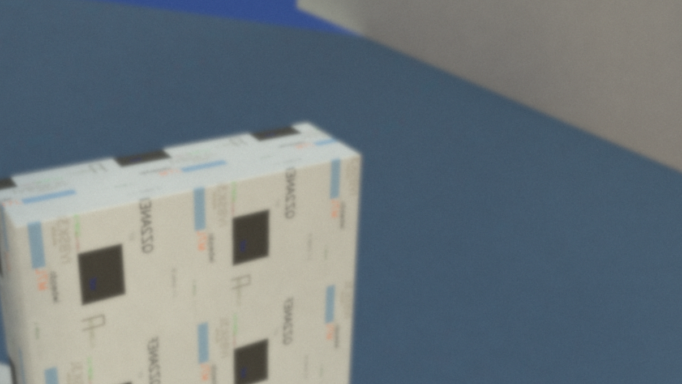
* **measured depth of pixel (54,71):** 416.4 cm
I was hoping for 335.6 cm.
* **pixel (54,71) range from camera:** 416.4 cm
